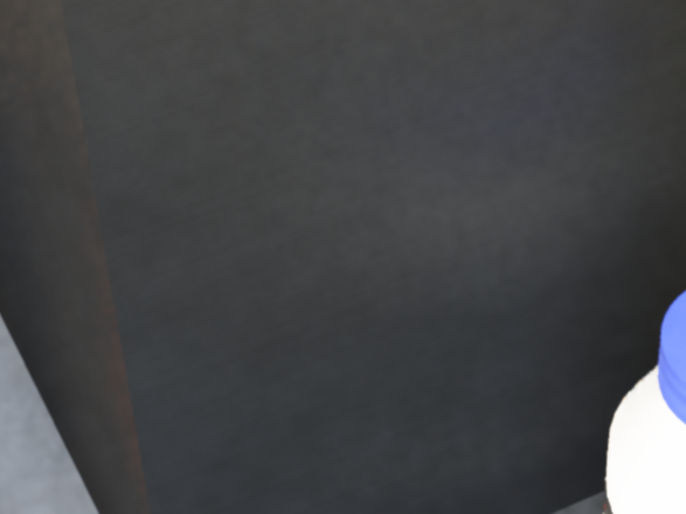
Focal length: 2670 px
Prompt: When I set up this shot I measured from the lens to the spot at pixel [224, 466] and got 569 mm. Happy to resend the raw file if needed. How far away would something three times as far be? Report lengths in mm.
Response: 1707

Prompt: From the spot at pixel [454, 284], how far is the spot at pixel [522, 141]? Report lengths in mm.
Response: 40

